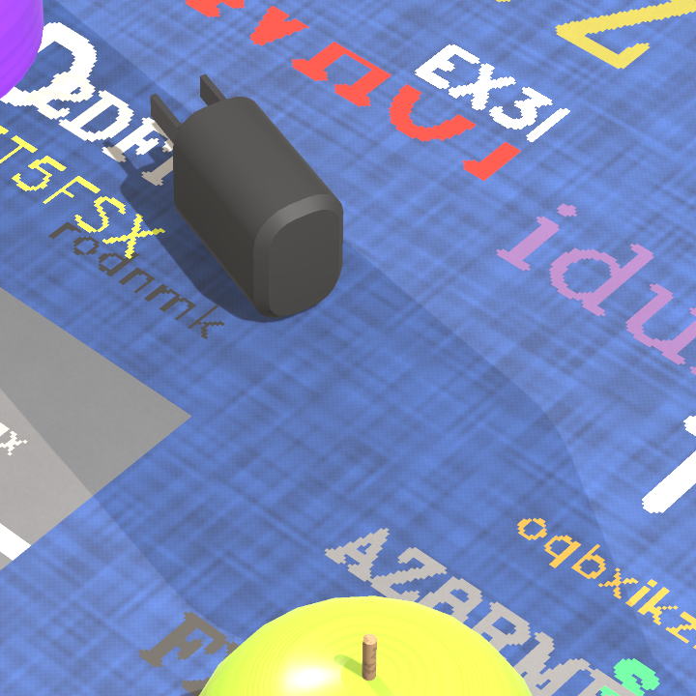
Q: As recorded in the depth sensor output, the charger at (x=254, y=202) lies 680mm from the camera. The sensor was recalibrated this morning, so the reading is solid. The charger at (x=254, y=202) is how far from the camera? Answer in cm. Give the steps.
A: Distance = 68.0 cm (as stated)
Answer: 68.0 cm
